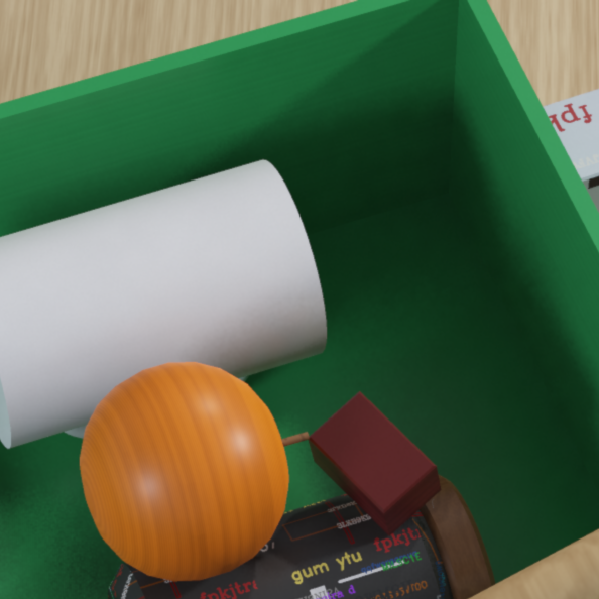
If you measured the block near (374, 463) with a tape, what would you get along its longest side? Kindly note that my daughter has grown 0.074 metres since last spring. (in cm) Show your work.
Distance from the camera ≈ 124.5 cm
Edges: (330, 418), (420, 508)
Apparent size = √((420 - 330)² + (508 - 418)²) = 127 px
Focal length ≈ 3840 px
Physical size = distance from the camera × apparent size / focal length = 124.5 × 127 / 3840 = 4.1 cm
